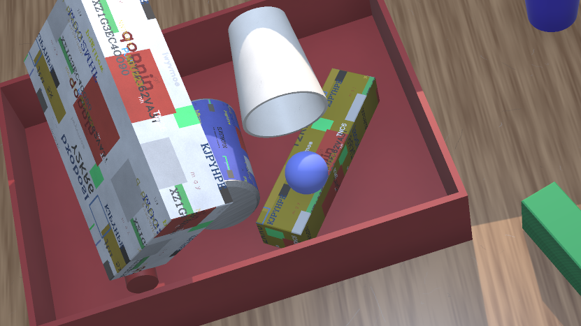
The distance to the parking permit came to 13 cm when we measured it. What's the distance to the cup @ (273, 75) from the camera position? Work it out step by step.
True size ≈ 12.3 cm
Endpoints: (239, 15), (293, 132)
Apparent size = √((293 - 239)² + (132 - 15)²) = 129 px
Focal length ≈ 1220 px
Depth = focal length · true size / apparent size = 1220 · 12.3 / 129 = 116.3 cm
